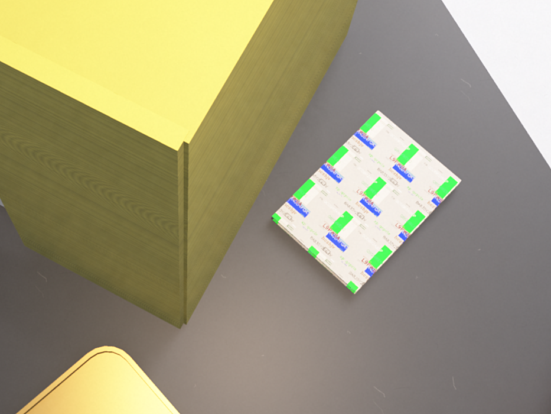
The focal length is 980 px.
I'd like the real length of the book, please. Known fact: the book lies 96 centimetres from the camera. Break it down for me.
Depth ≈ 96.0 cm (your figure)
Edge pixels: (312, 256), (418, 144)
Apparent size = √((418 − 312)² + (256 − 144)²) = 154 px
Real size = depth × apparent size / focal length = 96.0 × 154 / 980 = 15.1 cm
